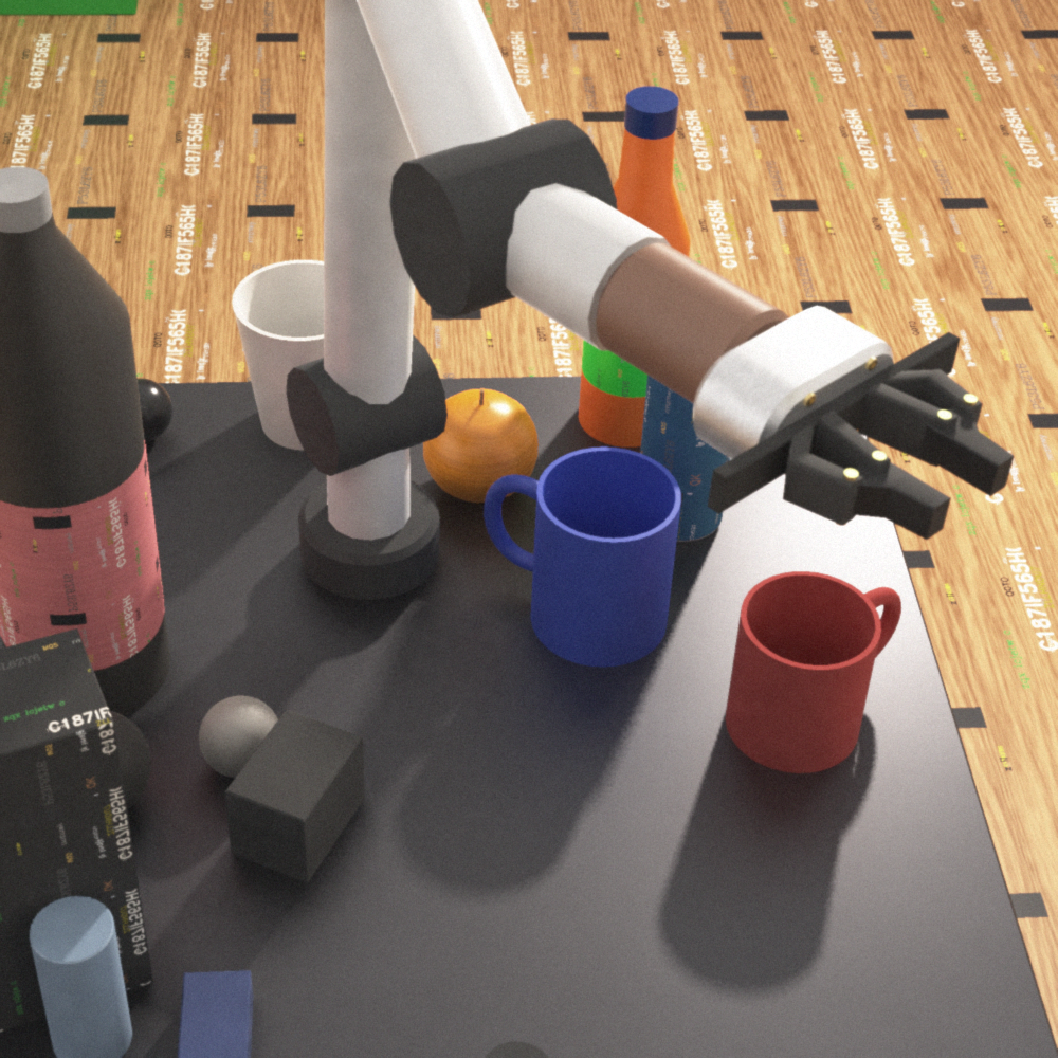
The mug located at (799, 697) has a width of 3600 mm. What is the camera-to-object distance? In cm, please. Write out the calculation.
3600 mm can't be right, so I'll go by the picture.
True size ≈ 7.0 cm
Edge pixels: (735, 658), (868, 686)
Size in pixels = √((868 − 735)² + (686 − 658)²) = 136 px
Focal length ≈ 2020 px
Depth = focal length × true size / size in pixels = 2020 × 7.0 / 136 = 104.0 cm
